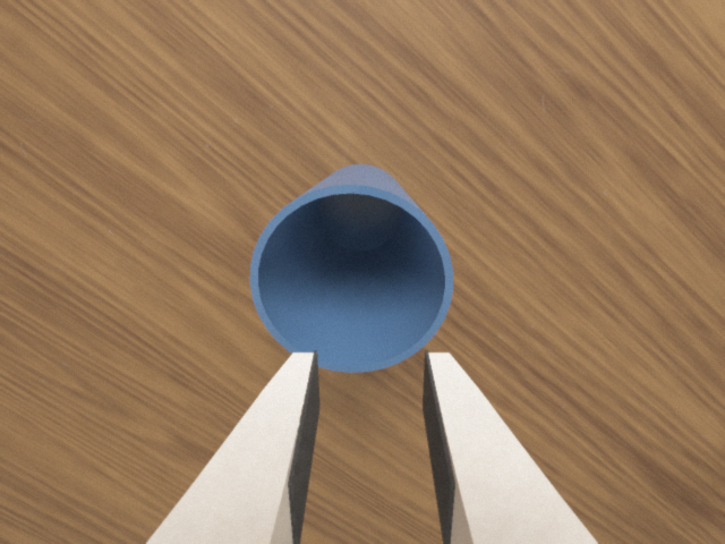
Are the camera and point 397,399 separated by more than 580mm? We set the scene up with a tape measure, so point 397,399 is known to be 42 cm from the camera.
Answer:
No
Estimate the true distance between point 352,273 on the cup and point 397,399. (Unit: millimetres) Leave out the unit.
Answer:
143
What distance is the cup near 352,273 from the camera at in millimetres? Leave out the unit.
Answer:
333
